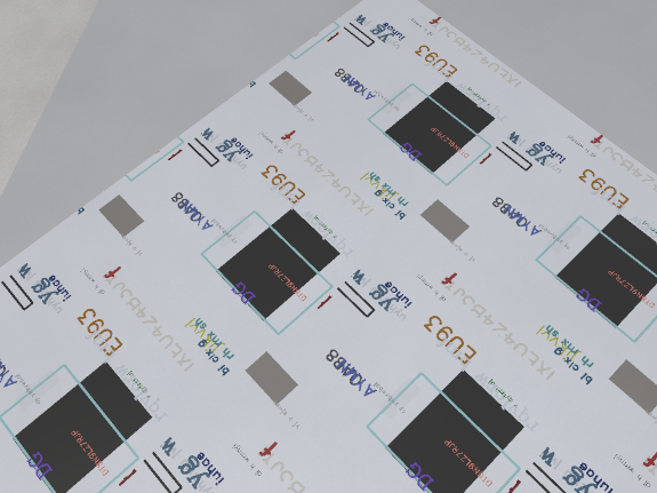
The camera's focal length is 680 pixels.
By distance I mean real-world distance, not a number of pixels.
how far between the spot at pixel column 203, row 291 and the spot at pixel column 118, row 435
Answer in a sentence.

The straight-line distance between the spot at pixel column 203, row 291 and the spot at pixel column 118, row 435 is 5.1 cm.

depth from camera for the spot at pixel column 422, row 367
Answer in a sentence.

The camera sees the spot at pixel column 422, row 367 at a depth of 21.1 cm.

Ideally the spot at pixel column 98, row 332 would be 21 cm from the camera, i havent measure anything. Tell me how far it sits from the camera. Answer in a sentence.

The spot at pixel column 98, row 332 is at a depth of 21.8 cm.

